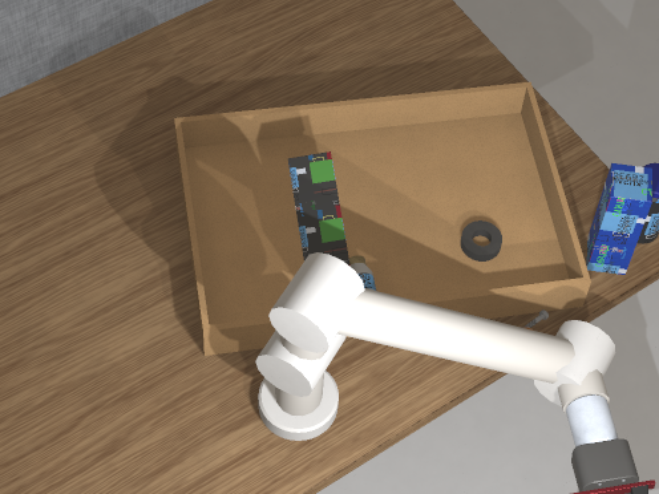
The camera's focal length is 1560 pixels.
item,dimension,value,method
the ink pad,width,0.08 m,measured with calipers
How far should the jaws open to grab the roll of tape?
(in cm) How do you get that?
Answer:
Distance ≈ 250.8 cm
Edges: (461, 236), (500, 245)
Size in pixels = √((500 − 461)² + (245 − 236)²) = 40 px
Physical size = distance × size in pixels ÷ focal length = 250.8 × 40 ÷ 1560 = 6.4 cm
